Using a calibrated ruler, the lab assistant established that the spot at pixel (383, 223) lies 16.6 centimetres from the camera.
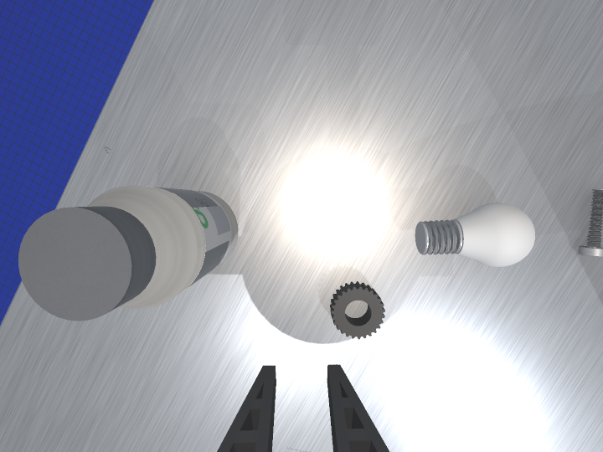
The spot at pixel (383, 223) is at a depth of 16.6 centimetres.
